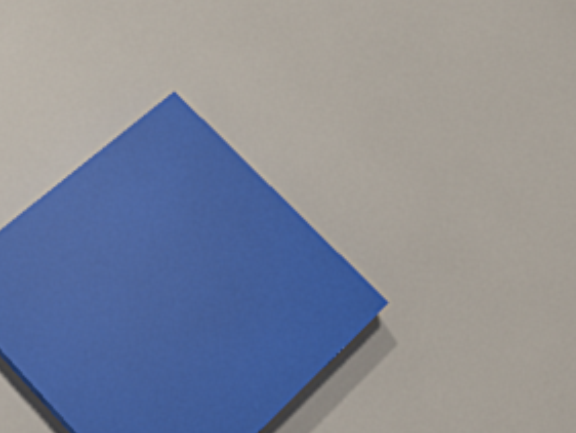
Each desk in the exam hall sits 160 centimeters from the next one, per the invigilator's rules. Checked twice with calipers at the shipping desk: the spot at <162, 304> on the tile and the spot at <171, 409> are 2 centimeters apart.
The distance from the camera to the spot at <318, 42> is 23.4 centimeters.
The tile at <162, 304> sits 19.6 centimeters from the camera.
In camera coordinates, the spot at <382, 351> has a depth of 21 centimeters.
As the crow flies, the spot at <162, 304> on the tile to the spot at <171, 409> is 2 centimeters.
